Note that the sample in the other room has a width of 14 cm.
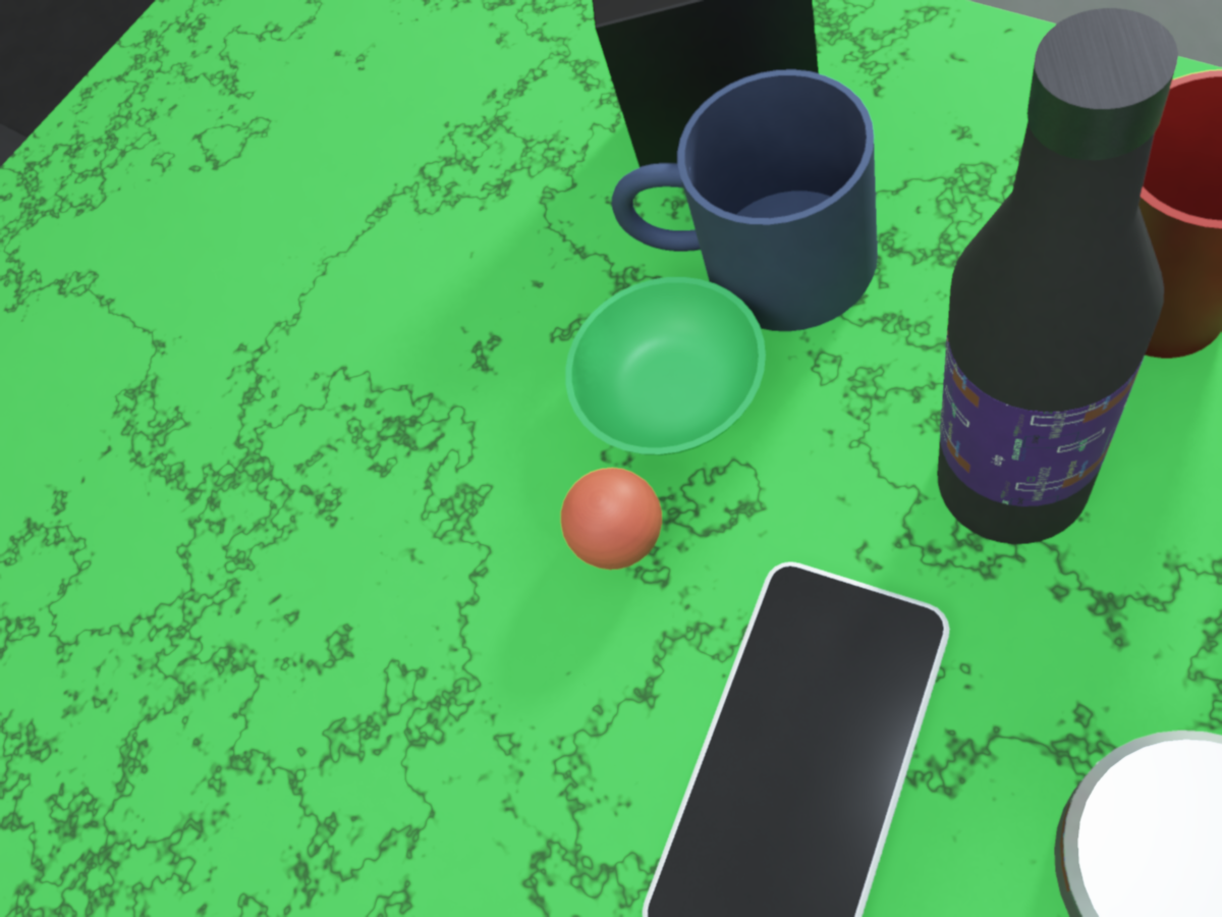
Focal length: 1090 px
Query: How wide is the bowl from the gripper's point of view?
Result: 9 cm
